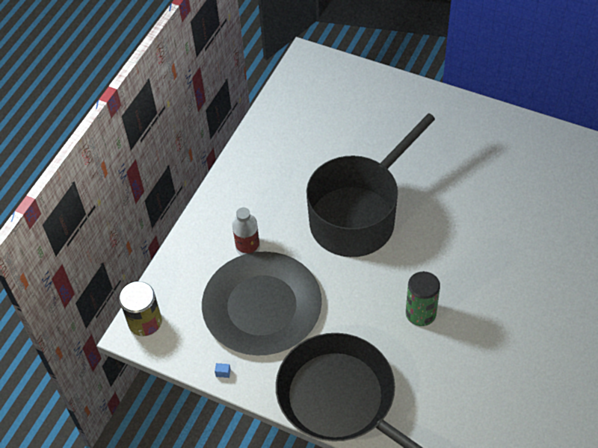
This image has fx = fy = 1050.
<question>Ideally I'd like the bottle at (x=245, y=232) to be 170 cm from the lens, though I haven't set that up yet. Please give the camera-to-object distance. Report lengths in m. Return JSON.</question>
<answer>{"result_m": 2.26}</answer>
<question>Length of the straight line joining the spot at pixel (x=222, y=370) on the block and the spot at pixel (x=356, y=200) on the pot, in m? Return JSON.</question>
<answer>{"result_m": 0.53}</answer>
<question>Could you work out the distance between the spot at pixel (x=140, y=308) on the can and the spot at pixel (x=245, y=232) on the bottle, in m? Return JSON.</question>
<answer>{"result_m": 0.28}</answer>
